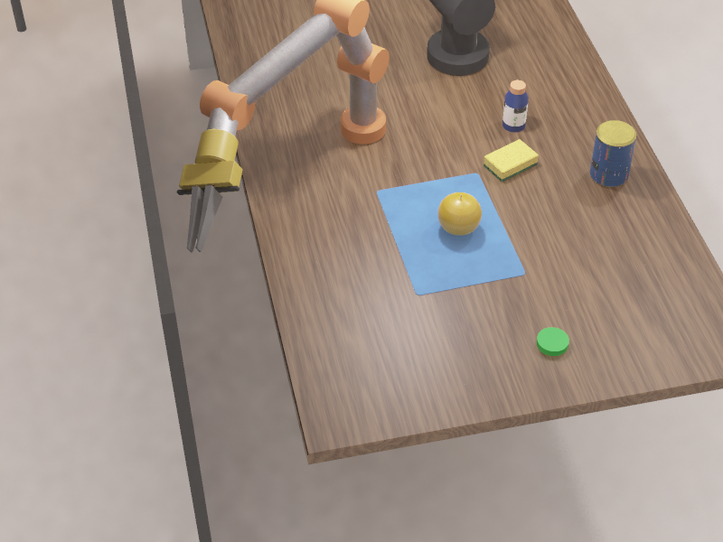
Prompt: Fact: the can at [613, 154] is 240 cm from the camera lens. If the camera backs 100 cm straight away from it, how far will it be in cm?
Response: 340 cm

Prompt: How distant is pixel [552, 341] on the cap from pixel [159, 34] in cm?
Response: 207 cm

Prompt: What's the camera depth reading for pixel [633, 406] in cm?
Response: 290 cm

